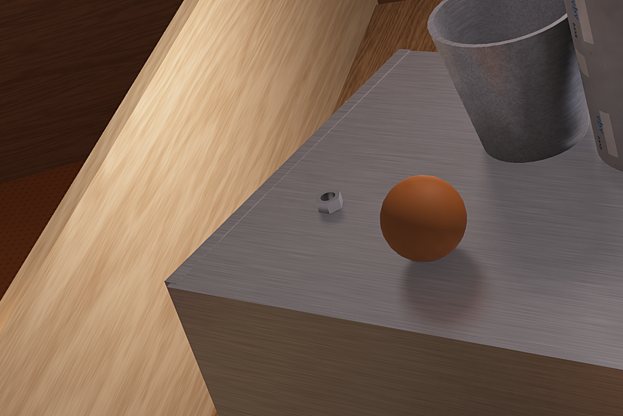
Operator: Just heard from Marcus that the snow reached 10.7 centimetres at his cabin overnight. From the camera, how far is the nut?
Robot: around 86 centimetres
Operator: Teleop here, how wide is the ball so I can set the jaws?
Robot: around 4.2 centimetres
